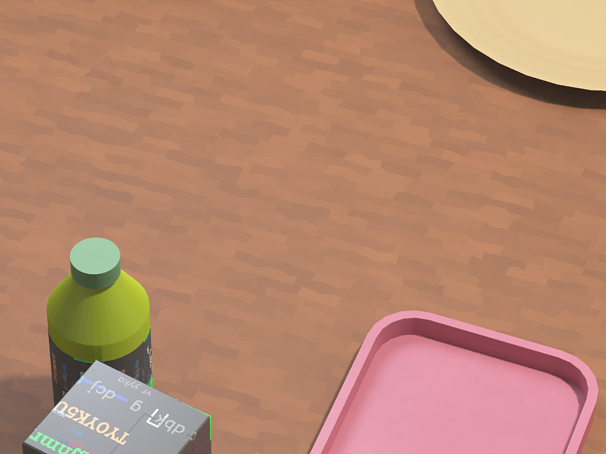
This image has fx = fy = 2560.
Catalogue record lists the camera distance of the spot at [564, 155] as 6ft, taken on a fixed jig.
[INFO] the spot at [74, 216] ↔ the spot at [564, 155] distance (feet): 1
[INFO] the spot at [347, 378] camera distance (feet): 5
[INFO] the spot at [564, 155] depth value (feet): 6
